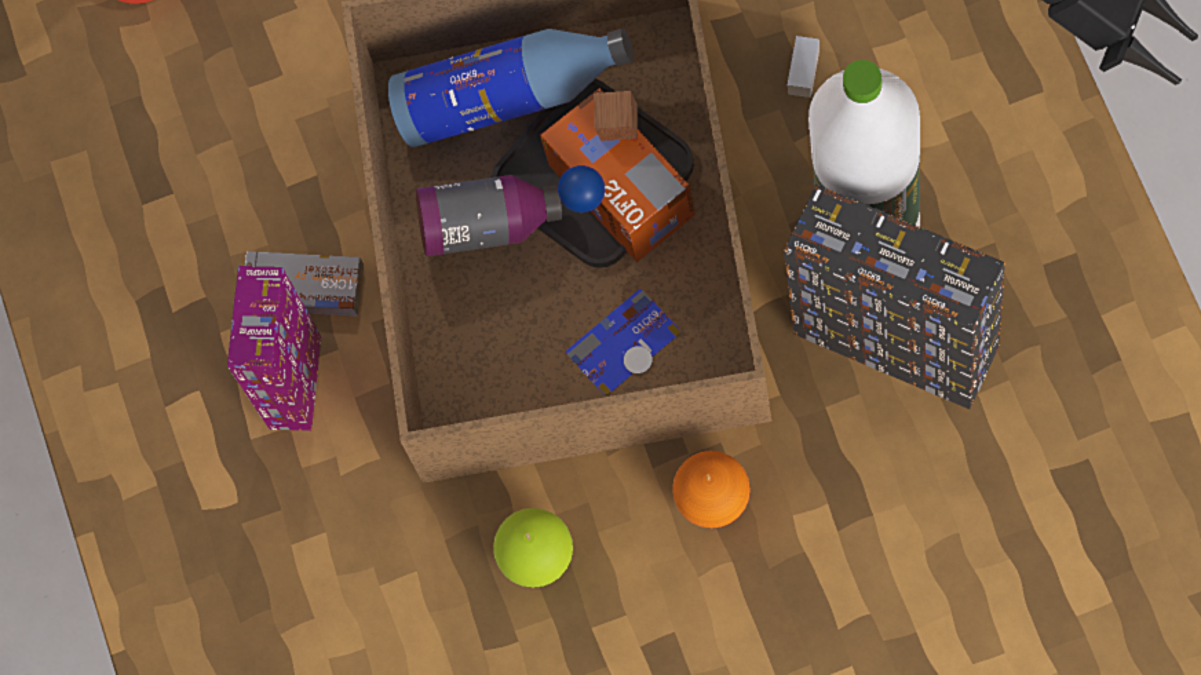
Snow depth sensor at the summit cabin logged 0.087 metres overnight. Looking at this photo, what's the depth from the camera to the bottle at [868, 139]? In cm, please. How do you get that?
Physical size ≈ 8.5 cm
Edges: (811, 143), (919, 143)
Size in the image = 919 - 811 = 108 px
Focal length ≈ 3100 px
Distance from the camera = focal length · physical size / size in the image = 3100 · 8.5 / 108 = 244.0 cm
